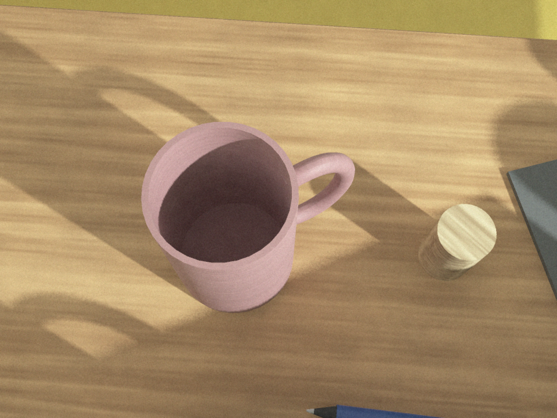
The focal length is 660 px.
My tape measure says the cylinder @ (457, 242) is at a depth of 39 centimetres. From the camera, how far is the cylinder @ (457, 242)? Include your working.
Distance = 39.0 cm (your figure)
No estimate is needed, so the answer is 39.0 cm.
